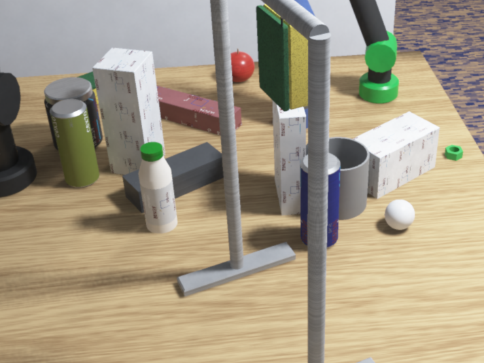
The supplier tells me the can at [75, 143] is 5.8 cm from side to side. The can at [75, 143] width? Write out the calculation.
True size = 5.8 cm (your figure)
No estimate is needed, so the answer is 5.8 cm.
